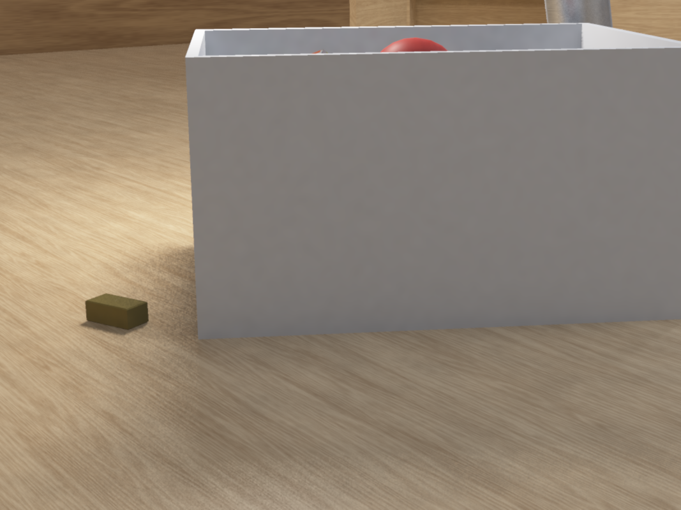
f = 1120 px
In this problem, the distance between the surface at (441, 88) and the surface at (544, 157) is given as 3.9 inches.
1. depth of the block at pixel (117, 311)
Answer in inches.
~35.7 inches
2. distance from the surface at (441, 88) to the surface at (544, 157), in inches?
3.9 inches
